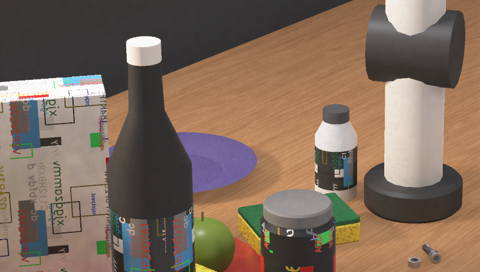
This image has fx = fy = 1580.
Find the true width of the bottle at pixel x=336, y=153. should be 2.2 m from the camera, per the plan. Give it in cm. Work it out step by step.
Depth ≈ 177.0 cm
Edges: (314, 153), (356, 153)
Size in the image = 356 - 314 = 42 px
Real size = depth · size in the image / focal length = 177.0 · 42 / 1580 = 4.7 cm
